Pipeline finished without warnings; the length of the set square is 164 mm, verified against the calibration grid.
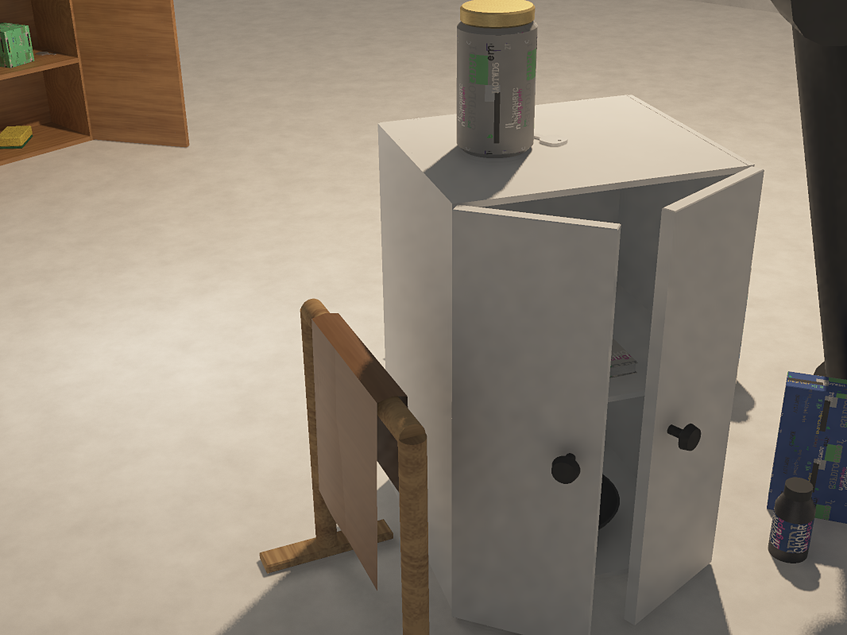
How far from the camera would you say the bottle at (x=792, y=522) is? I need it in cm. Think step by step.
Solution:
Real span ~ 10.3 cm
Endpoints: (785, 562), (800, 478)
Apparent span = sqrt((800 - 785)**2 + (562 - 478)**2) = 85 px
Focal length ~ 1110 px
Distance from the camera = focal length * real span / apparent span = 1110 * 10.3 / 85 = 134.5 cm
